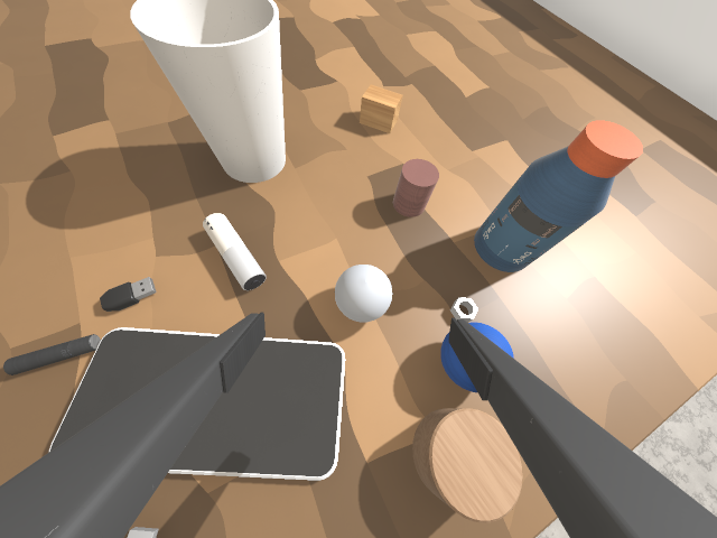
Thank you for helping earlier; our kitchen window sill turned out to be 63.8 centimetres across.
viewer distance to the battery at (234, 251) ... 20 centimetres
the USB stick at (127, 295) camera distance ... 18.8 centimetres
